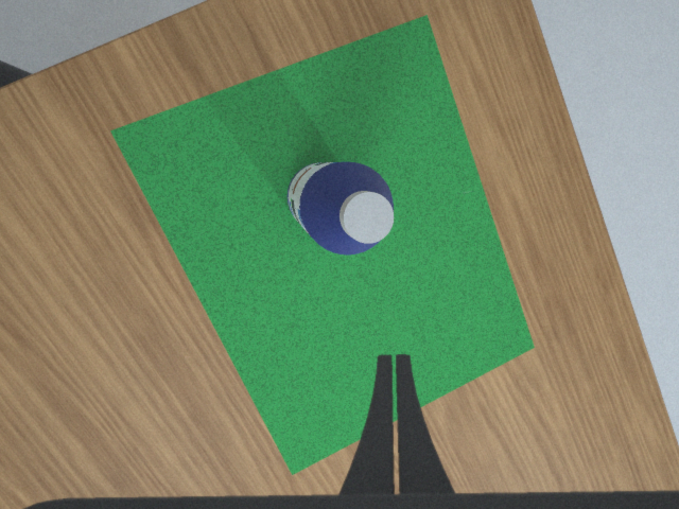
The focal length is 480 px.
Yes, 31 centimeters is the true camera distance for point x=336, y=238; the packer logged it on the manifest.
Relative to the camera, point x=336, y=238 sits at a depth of 31 centimeters.
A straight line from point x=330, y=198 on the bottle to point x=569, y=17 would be 135 centimeters long.
